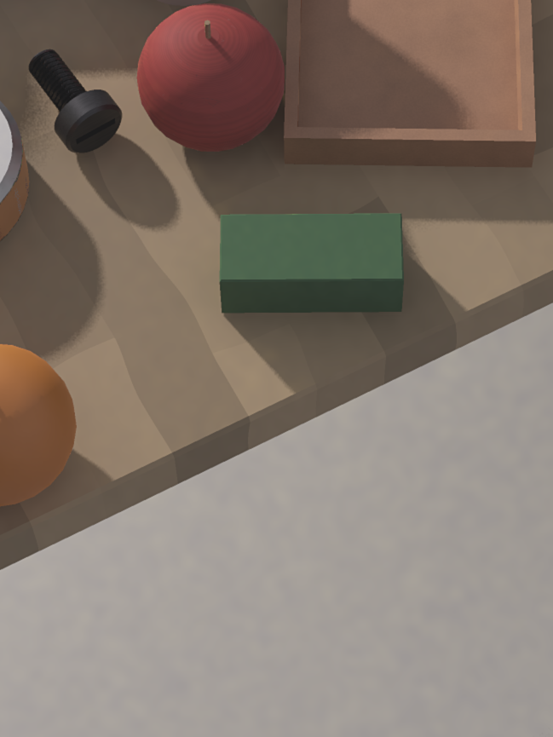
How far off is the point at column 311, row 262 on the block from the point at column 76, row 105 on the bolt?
0.135 m
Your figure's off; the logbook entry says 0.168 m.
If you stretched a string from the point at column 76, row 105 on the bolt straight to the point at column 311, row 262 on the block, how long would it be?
0.168 m
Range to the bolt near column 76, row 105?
1.243 m
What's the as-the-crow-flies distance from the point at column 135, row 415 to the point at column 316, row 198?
0.17 m
